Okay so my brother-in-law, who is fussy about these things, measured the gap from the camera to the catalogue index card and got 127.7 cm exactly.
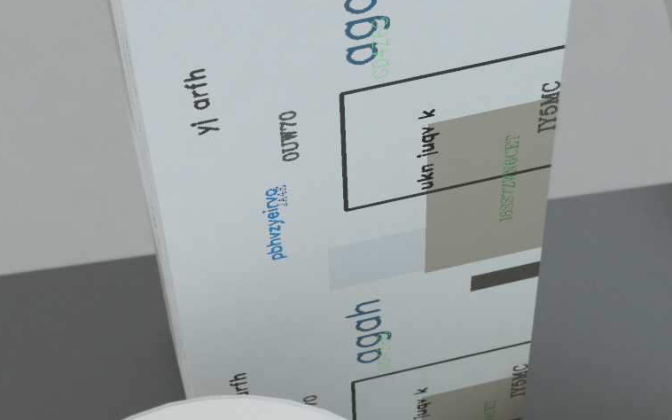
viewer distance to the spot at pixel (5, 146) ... 167.5 cm
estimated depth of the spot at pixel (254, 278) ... 28.2 cm
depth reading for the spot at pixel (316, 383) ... 31.3 cm
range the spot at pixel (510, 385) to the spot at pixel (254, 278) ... 7.3 cm
